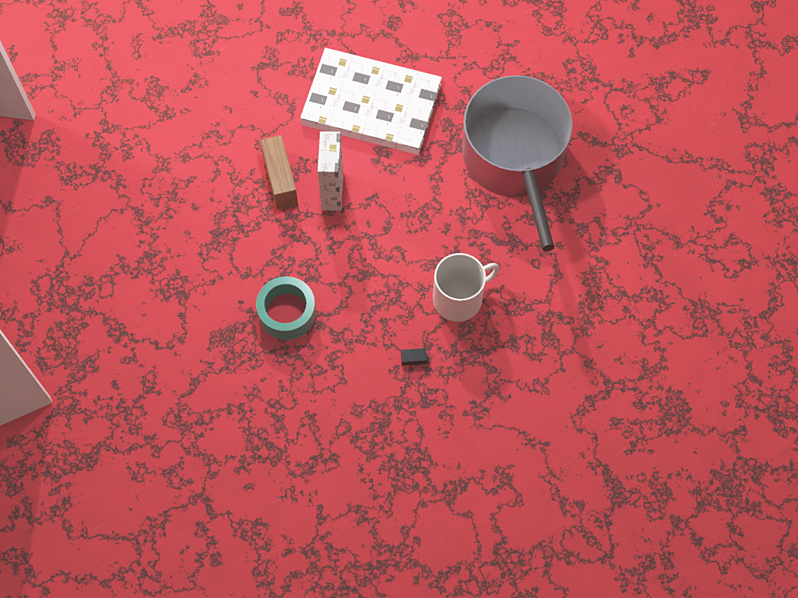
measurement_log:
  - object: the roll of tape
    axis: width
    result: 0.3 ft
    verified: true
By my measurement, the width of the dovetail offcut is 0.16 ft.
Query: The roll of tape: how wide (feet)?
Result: 0.3 ft
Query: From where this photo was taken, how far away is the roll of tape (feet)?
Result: 7.3 ft
